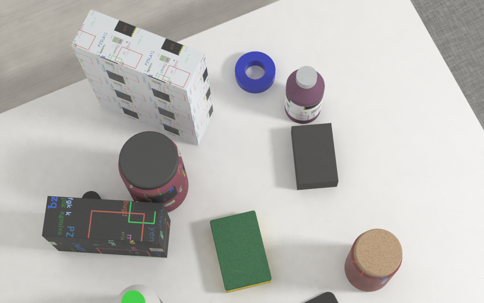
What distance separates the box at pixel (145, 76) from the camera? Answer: 112.1 cm
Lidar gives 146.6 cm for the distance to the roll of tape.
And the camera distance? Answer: 146.6 cm
